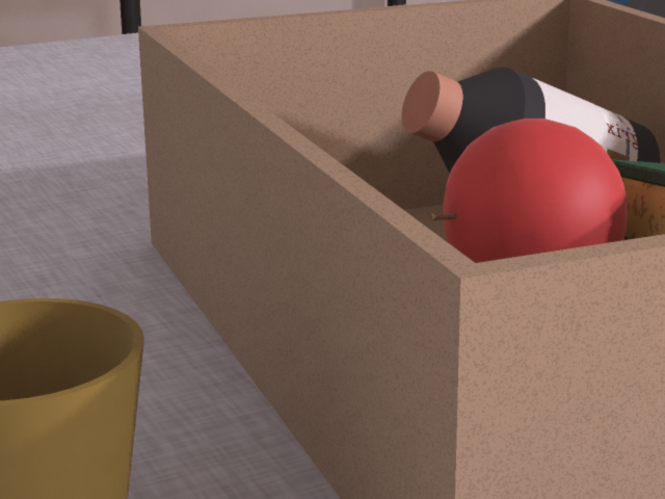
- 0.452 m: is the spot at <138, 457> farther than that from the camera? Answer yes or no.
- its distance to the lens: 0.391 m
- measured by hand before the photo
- no
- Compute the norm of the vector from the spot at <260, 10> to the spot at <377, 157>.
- 1.913 m
